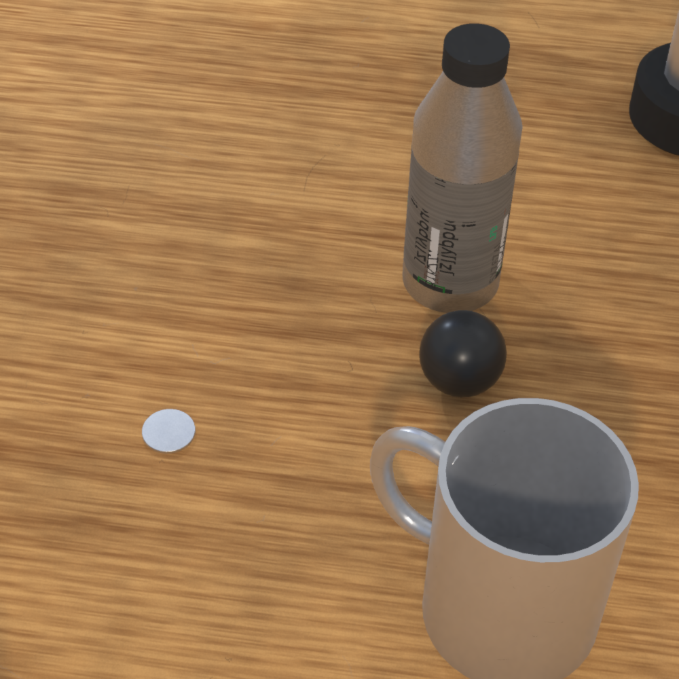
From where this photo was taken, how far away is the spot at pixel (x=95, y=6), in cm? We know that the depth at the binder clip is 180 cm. Approximately 92.9 cm.
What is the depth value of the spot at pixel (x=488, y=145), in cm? Approximately 68.2 cm.
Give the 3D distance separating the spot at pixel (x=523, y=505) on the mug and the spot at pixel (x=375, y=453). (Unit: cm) Approximately 7.7 cm.
